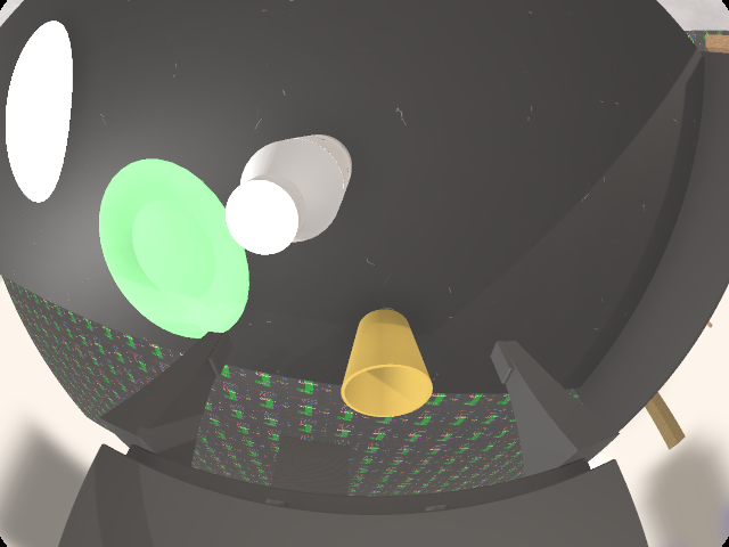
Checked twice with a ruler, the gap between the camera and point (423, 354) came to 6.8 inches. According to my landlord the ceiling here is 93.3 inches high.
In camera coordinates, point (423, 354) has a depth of 6.8 inches.
